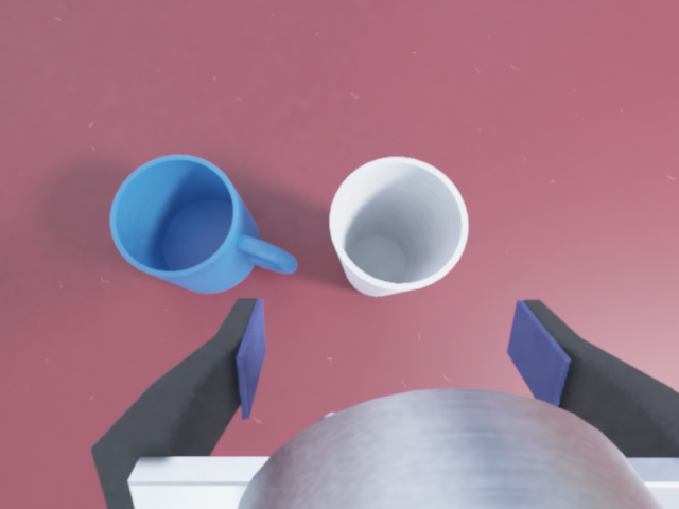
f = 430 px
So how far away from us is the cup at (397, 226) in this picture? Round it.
30 centimeters
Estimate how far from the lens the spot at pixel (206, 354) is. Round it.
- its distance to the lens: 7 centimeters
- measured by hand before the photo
7 centimeters
